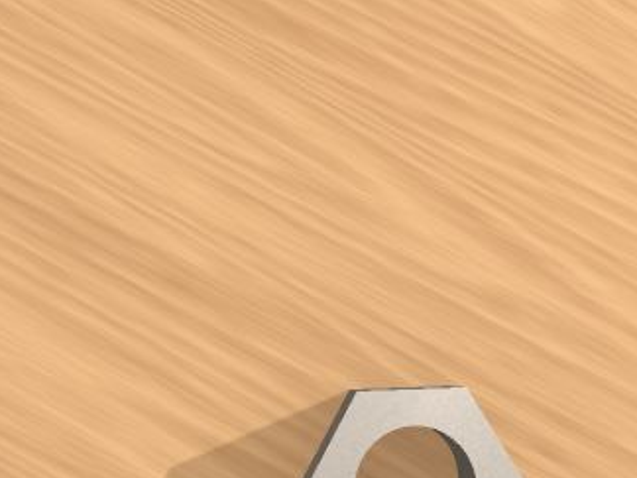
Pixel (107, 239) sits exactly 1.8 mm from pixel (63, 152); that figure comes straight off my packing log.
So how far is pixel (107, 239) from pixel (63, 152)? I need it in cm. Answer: Roughly 1.8 centimetres. The 1.8 mm figure must have the wrong number or unit.
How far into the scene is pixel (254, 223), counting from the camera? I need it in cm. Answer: 18.3 centimetres
